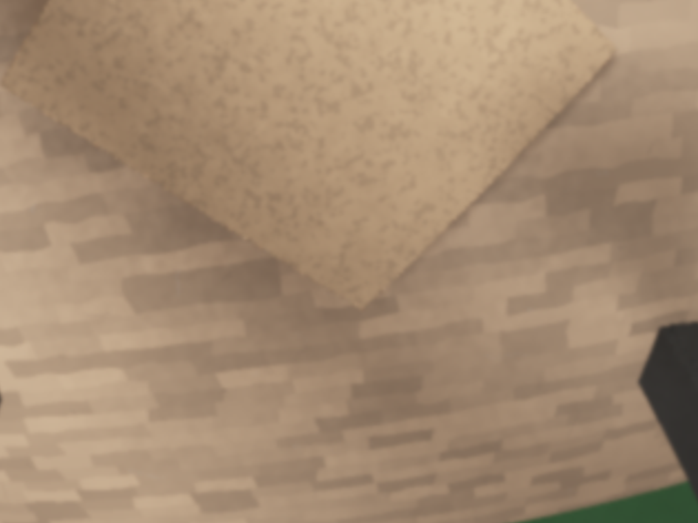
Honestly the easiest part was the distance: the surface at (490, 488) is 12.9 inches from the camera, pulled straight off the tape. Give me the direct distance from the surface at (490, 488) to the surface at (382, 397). About 3.5 inches.
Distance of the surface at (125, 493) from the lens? About 11.9 inches.
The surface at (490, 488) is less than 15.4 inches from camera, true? Yes.
